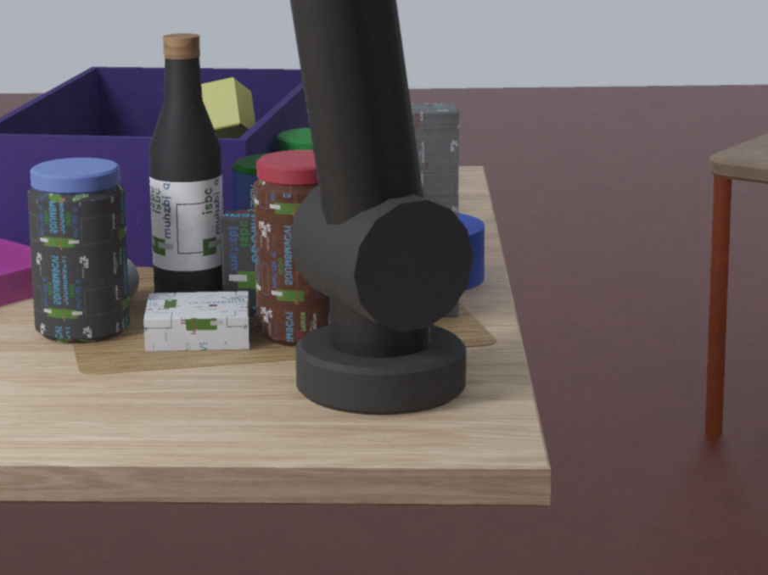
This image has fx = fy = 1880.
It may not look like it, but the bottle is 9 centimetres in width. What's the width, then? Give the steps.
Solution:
Physical size = 9.0 cm (given)
So the width is 9.0 cm.
